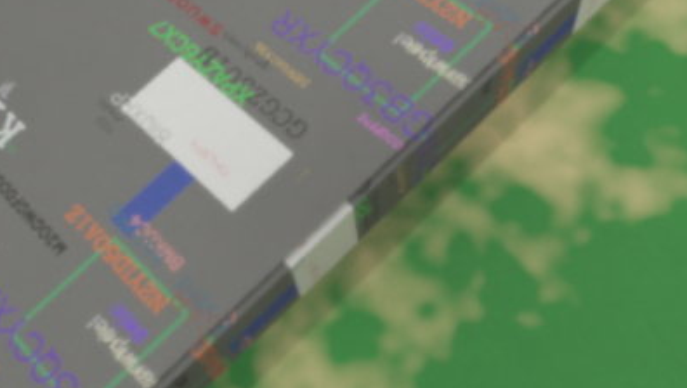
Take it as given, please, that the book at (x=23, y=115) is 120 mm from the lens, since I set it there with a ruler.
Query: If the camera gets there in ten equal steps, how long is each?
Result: 12 mm
